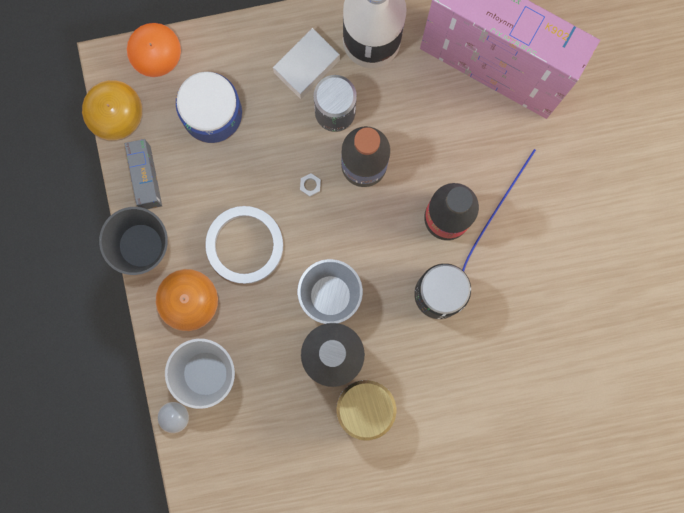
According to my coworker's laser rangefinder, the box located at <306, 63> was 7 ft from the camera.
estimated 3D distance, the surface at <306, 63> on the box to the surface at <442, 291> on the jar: 1 ft
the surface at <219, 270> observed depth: 7 ft
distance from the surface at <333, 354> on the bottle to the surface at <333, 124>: 1 ft
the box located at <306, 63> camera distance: 7 ft
